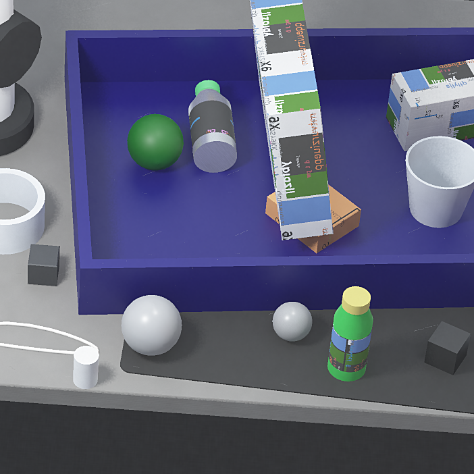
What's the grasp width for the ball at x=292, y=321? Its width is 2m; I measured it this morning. 2m can't be right. It looks like about 0.04m.
